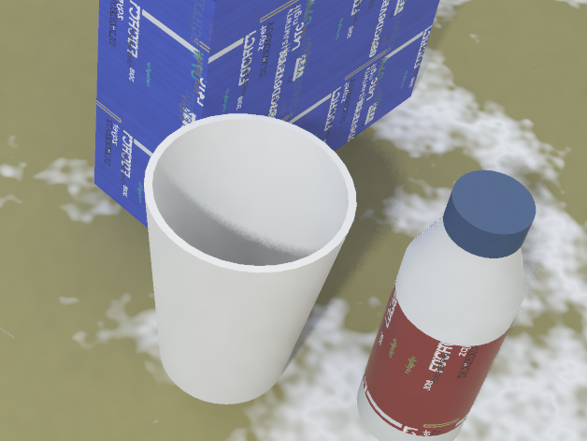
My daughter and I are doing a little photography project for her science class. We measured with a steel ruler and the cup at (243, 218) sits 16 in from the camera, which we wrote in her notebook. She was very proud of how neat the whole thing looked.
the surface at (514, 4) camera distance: 23 in.
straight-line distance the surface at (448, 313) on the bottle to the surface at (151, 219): 4 in.
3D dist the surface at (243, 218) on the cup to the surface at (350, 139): 4 in.
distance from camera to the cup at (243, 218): 16 in.
